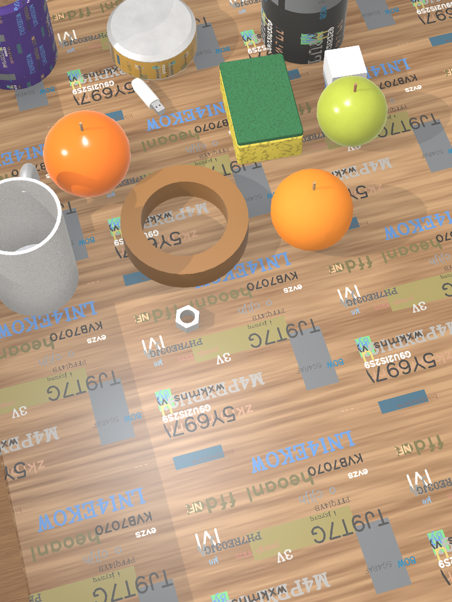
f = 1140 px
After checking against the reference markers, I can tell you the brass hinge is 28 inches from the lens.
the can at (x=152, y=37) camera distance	42.1 inches.
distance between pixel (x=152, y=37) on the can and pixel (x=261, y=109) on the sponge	5.2 inches.
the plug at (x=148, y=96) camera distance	42 inches.
